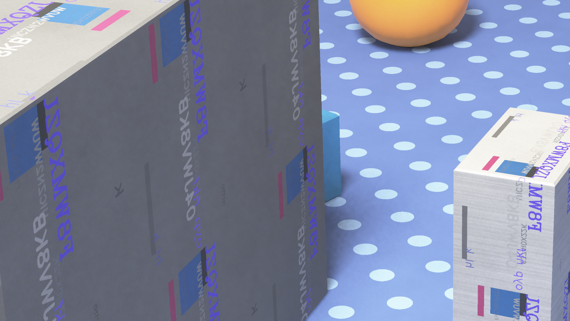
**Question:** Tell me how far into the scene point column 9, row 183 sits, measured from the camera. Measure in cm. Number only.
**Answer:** 43.5

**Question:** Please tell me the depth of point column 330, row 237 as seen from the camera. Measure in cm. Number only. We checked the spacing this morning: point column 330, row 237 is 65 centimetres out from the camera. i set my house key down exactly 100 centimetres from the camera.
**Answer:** 65

